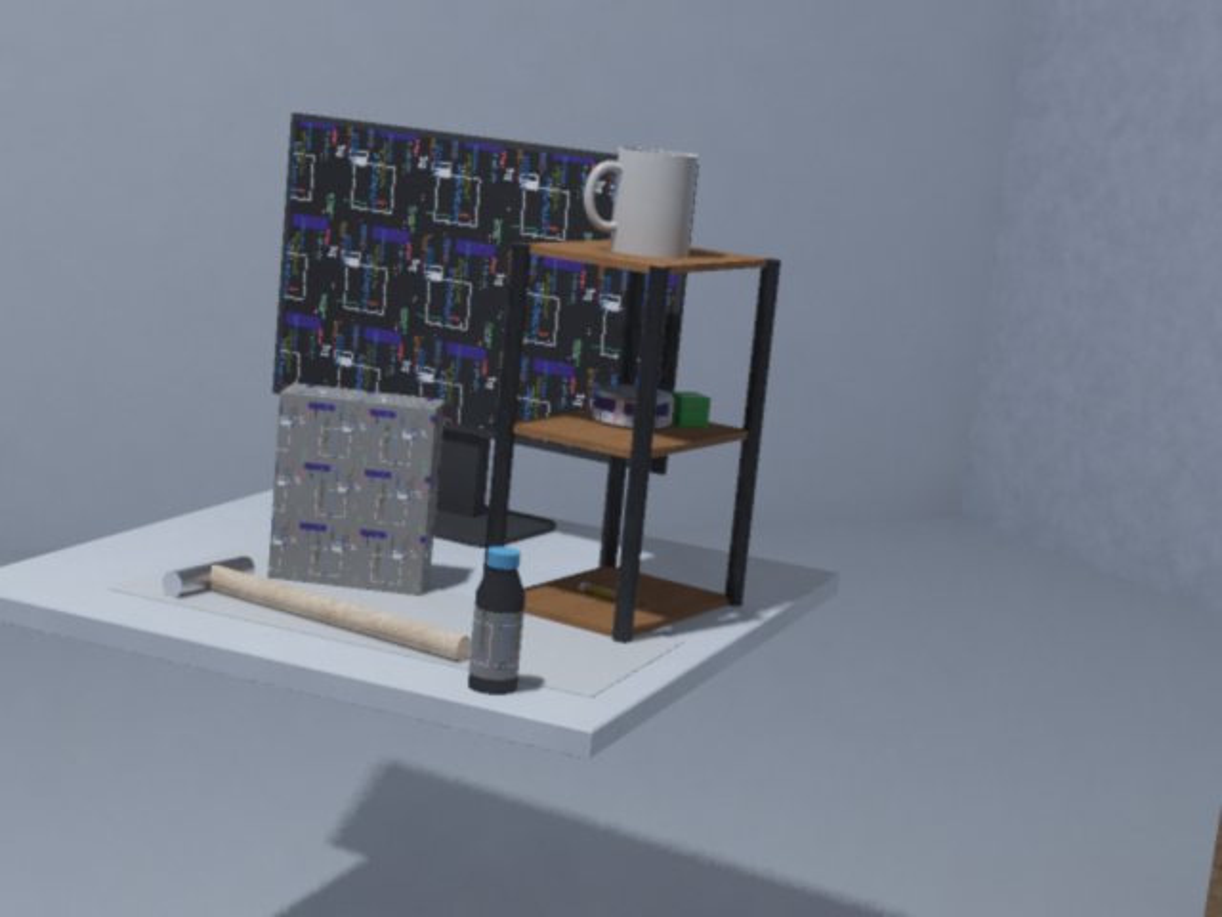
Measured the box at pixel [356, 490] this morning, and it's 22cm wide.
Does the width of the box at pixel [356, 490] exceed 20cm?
yes
